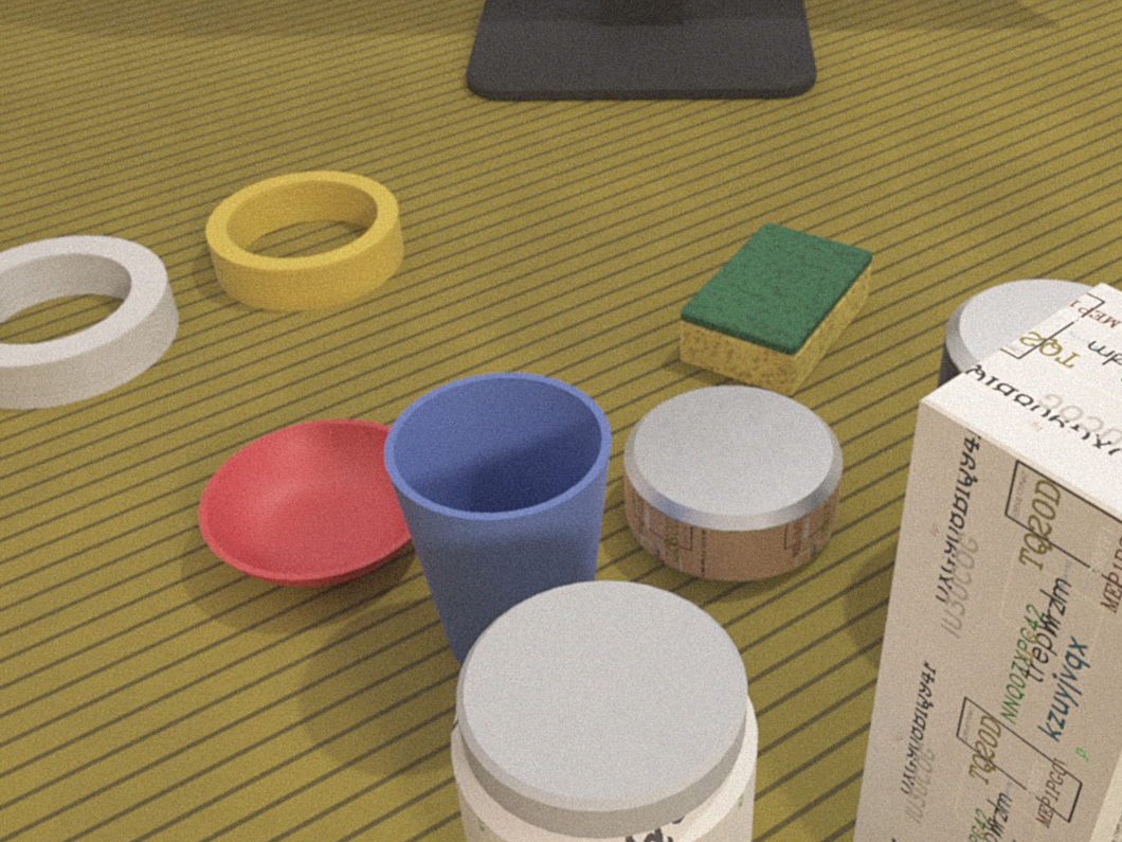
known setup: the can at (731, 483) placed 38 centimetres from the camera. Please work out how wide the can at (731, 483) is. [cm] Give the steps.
Distance ~ 38.0 cm, as given
Edges: (625, 484), (839, 484)
Span in the image = 839 - 625 = 214 px
Focal length ~ 1340 px
Physical span = distance * span in the image / focal length = 38.0 * 214 / 1340 = 6.1 cm
